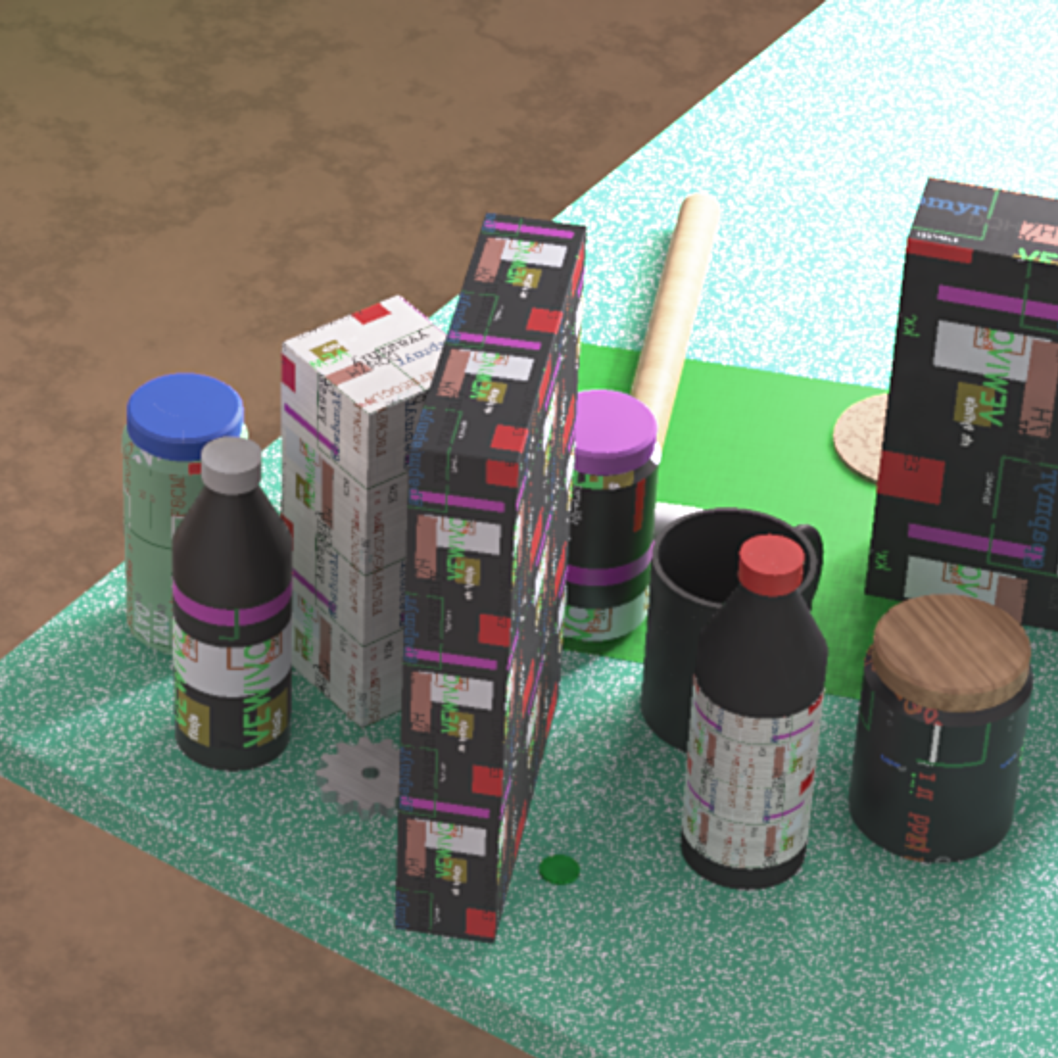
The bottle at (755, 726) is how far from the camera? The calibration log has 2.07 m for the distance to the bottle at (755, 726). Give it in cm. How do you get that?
Depth = 207.0 cm (as stated)
No estimate is needed, so the answer is 207.0 cm.
